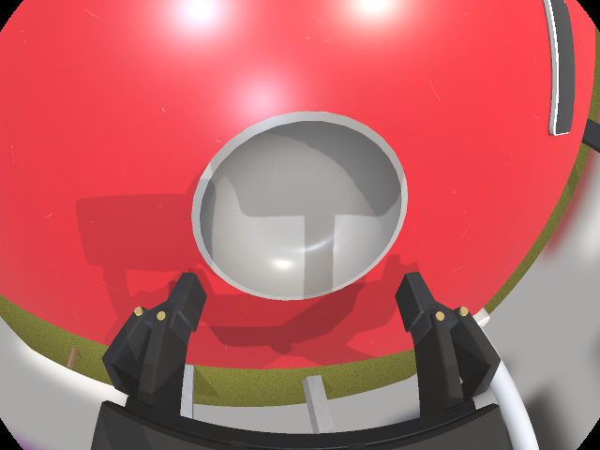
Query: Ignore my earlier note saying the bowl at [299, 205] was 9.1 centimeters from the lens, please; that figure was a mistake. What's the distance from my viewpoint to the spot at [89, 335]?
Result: 14.4 centimeters.
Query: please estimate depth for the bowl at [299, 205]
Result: 9.8 centimeters.
